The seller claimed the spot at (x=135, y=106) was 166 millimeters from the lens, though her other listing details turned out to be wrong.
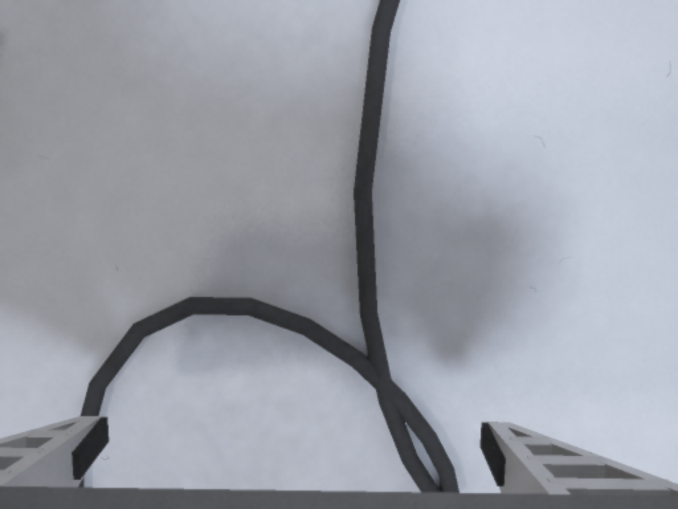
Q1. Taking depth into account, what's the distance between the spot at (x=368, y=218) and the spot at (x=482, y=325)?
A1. About 42 millimeters.

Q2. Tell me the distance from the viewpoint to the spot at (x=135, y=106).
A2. About 163 millimeters.

